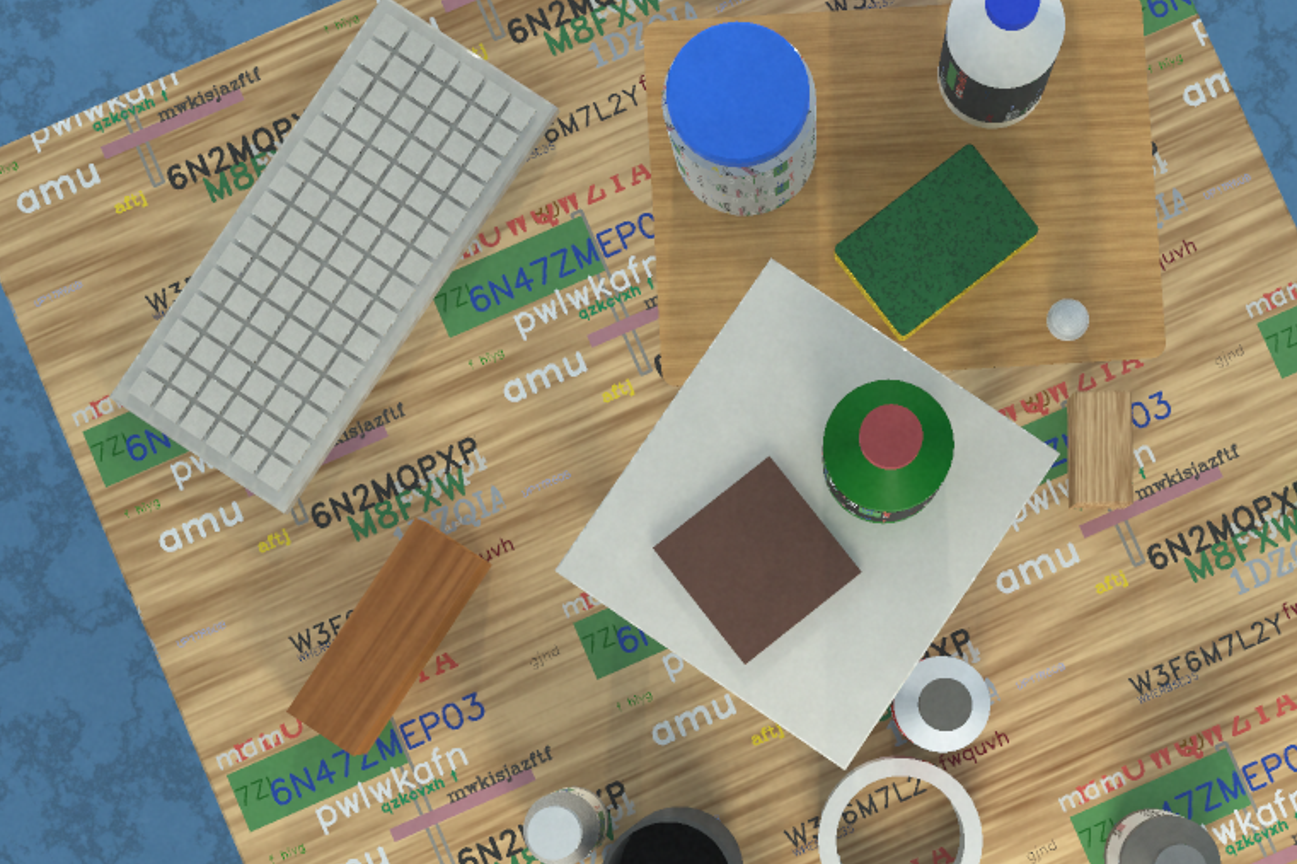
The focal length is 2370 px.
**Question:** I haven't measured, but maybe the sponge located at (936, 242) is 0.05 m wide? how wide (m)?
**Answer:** The sponge located at (936, 242) has a width of 0.07 m.

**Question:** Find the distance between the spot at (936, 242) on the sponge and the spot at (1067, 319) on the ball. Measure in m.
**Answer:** The Euclidean distance from the spot at (936, 242) on the sponge to the spot at (1067, 319) on the ball measures 0.09 m.

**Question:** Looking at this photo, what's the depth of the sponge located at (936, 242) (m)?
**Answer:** The camera is separated from the sponge located at (936, 242) by 1.44 m.

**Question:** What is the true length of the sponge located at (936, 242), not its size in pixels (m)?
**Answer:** The longest visible dimension of the sponge located at (936, 242) is 0.11 m.

